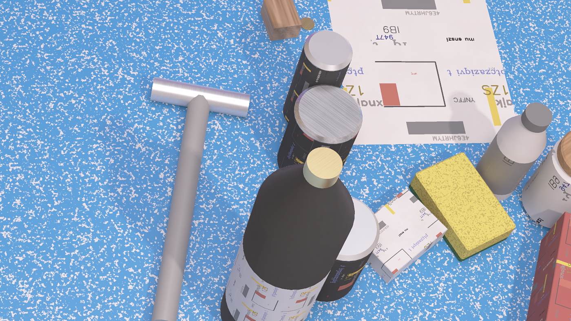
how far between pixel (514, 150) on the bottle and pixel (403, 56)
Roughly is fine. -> 0.2 meters.
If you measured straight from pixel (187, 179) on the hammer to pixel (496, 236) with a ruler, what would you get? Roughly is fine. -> 0.3 meters.
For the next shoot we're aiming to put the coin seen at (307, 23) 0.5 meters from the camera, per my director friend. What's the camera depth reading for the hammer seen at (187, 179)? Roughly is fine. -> 1.2 meters.
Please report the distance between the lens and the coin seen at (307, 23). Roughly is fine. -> 1.4 meters.
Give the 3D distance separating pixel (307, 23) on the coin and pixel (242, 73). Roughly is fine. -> 0.1 meters.
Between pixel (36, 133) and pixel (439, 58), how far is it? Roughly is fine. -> 0.5 meters.
